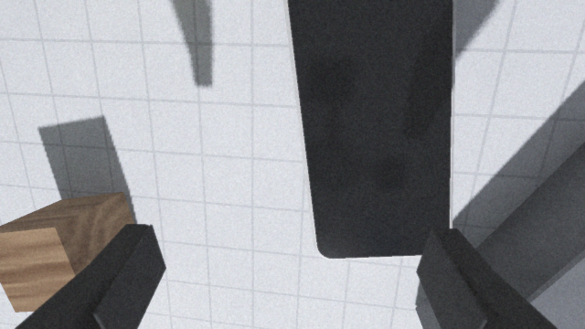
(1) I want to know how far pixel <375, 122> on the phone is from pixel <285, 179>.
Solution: Straight line: 2.1 in.
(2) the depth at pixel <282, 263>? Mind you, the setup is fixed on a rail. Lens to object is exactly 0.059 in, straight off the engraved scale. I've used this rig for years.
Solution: Roughly 6.5 in. The 0.059 in figure must have the wrong number or unit.
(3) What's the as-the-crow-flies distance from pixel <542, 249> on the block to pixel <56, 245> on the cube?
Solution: ~8.2 in
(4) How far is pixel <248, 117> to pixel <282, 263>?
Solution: Roughly 3.4 in.
